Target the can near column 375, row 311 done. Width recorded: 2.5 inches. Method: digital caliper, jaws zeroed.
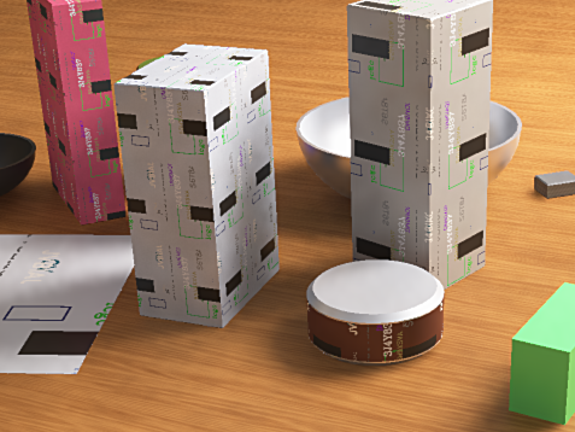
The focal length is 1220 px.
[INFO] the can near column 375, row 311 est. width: 2.5 inches
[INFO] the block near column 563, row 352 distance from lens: 20.1 inches
